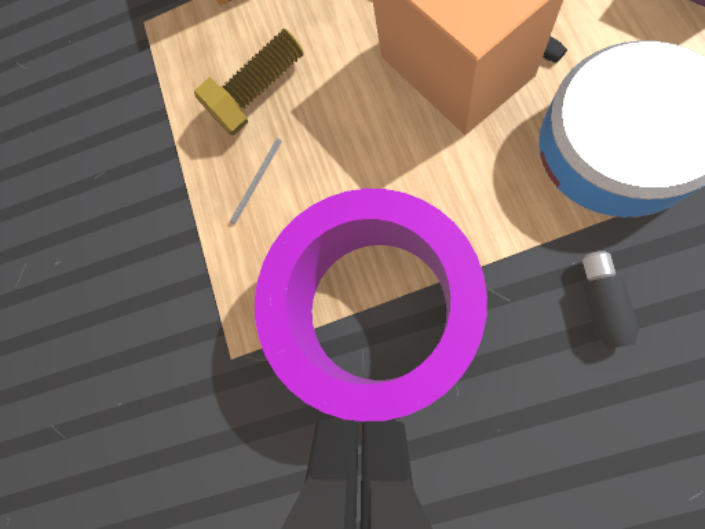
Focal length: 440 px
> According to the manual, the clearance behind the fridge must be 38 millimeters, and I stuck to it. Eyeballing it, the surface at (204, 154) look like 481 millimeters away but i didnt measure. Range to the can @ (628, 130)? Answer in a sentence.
The camera sees the can @ (628, 130) at a depth of 209 millimeters.
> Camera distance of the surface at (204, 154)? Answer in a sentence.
Measured from the camera, the surface at (204, 154) is 287 millimeters away.
